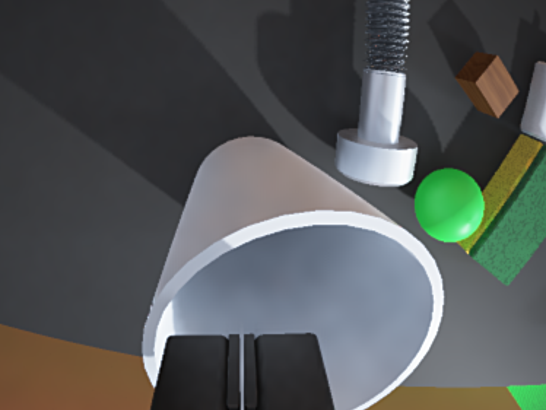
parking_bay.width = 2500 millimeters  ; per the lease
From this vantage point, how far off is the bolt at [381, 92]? 149 millimeters.
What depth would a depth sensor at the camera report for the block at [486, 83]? 165 millimeters.
